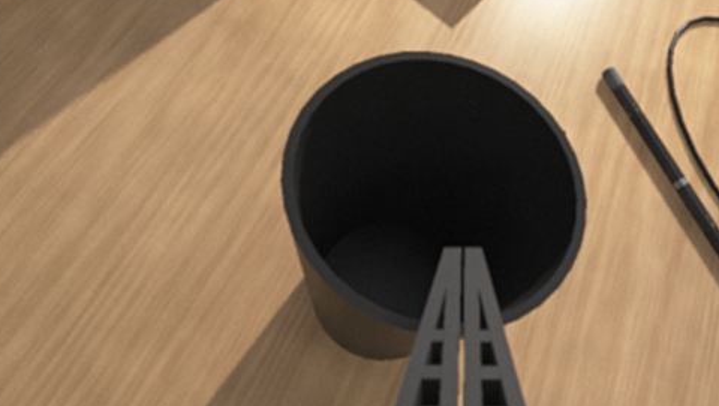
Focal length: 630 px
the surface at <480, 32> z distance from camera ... 32.3 cm.
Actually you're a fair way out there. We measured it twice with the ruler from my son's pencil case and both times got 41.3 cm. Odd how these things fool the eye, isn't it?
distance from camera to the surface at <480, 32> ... 41.3 cm.
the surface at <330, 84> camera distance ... 22.3 cm.
